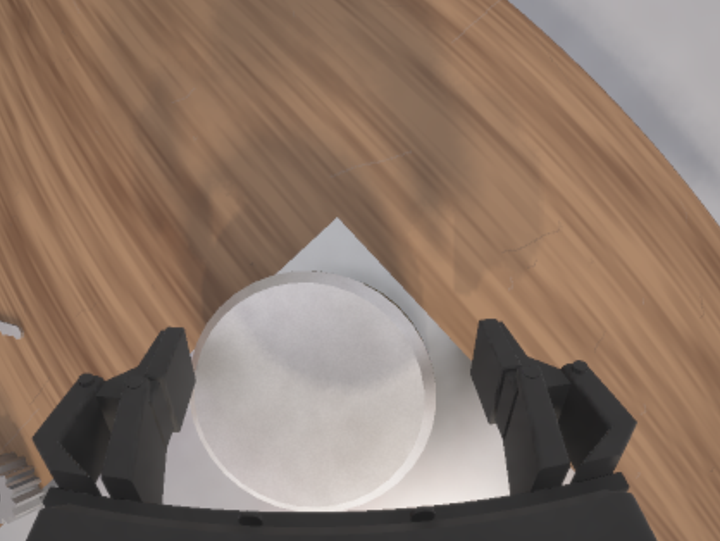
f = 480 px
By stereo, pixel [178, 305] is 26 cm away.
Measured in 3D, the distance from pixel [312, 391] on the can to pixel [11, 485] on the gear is 22.6 cm.
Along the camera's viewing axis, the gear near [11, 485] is 23.8 cm out.
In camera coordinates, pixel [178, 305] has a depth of 26 cm.
